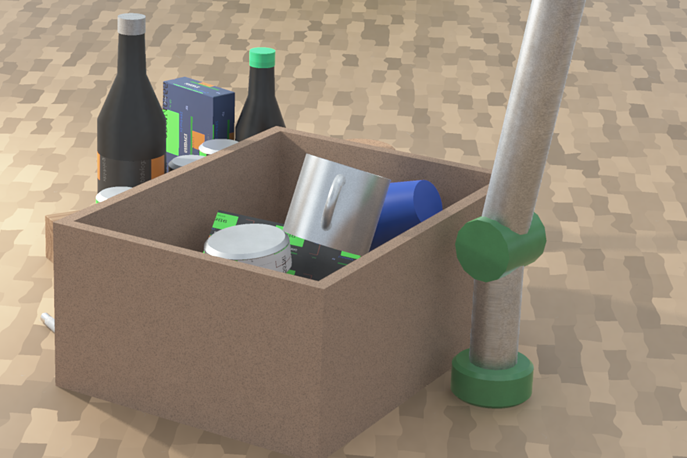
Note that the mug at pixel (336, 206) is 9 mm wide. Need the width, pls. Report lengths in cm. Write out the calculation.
9 mm can't be right, so I'll go by the picture.
Depth ≈ 190.5 cm
Opposite edges: (294, 192), (378, 219)
Size in the image = √((378 − 294)² + (219 − 192)²) = 88 px
Focal length ≈ 1930 px
Actual size = depth × size in the image ÷ focal length = 190.5 × 88 ÷ 1930 = 8.7 cm
